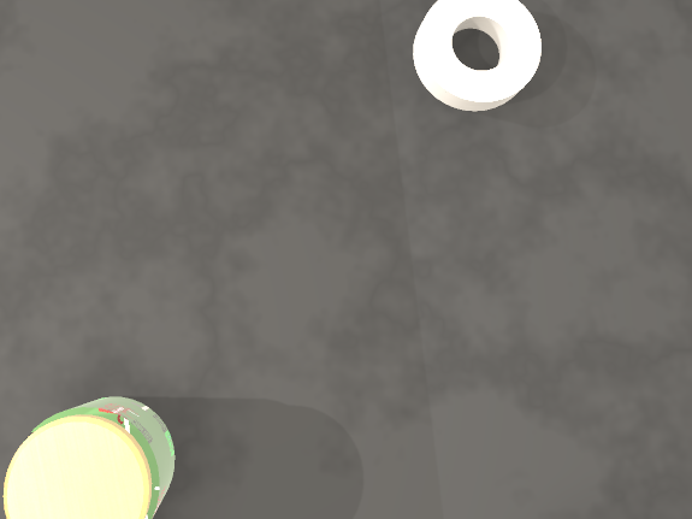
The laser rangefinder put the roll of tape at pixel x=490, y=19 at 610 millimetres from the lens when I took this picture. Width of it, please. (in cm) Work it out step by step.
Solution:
Depth = 61.0 cm (from the question)
Endpoints: (431, 93), (520, 3)
Size in the image = √((520 − 431)² + (93 − 3)²) = 127 px
Focal length ≈ 880 px
Actual size = depth × size in the image / focal length = 61.0 × 127 / 880 = 8.8 cm
